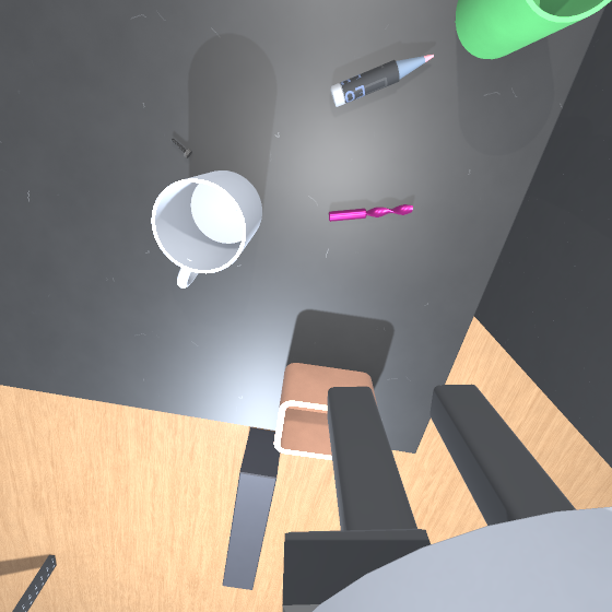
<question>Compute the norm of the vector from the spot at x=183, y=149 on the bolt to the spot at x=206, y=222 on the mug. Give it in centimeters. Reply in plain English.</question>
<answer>The segment joining the spot at x=183, y=149 on the bolt and the spot at x=206, y=222 on the mug has a length of 7.5 centimetres.</answer>
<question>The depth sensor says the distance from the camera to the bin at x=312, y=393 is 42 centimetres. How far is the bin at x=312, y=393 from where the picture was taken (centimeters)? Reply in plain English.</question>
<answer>Seen from the camera, the bin at x=312, y=393 lies at a depth of 42 centimetres.</answer>
